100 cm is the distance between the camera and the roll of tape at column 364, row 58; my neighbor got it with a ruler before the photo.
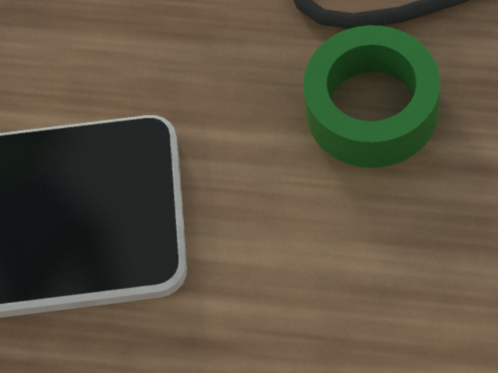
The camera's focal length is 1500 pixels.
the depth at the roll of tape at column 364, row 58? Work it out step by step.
Depth = 100.0 cm (given)
Answer: 100.0 cm
